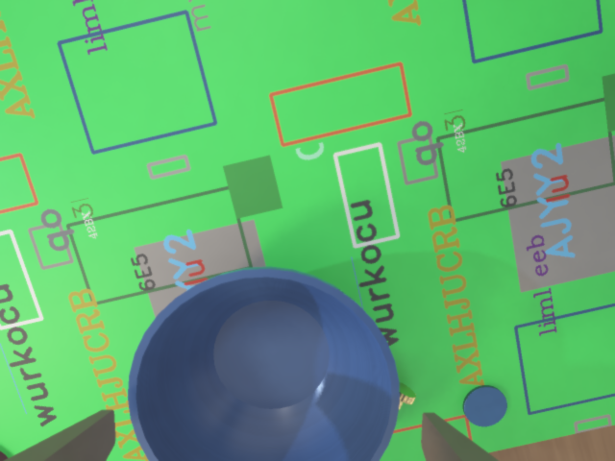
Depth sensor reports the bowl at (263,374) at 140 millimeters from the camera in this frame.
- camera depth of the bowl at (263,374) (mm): 140
